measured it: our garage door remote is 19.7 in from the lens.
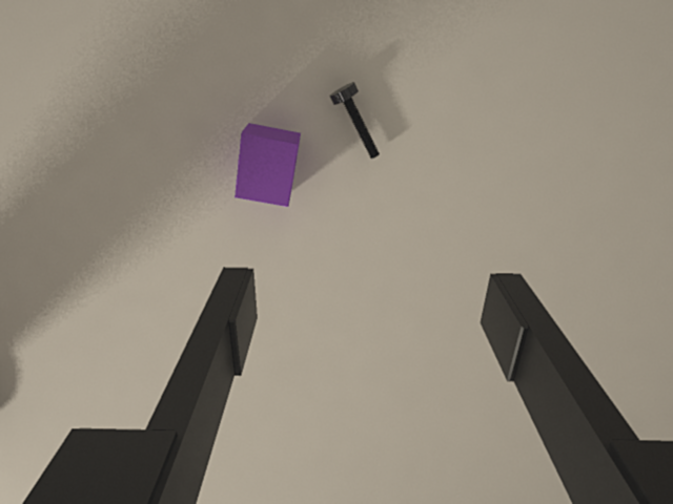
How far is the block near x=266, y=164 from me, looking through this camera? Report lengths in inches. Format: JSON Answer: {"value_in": 7.3}
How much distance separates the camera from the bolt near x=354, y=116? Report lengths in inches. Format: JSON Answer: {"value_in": 7.5}
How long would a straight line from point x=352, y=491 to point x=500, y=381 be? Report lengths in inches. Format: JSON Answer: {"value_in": 5.3}
